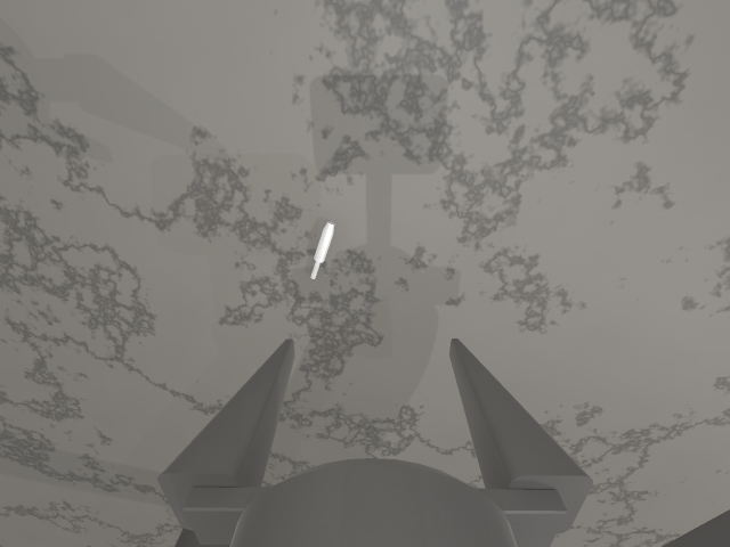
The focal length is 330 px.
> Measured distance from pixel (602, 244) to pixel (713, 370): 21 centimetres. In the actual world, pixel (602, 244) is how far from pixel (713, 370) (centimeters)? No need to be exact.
21 centimetres
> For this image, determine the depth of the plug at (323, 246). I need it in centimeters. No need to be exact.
about 29 centimetres
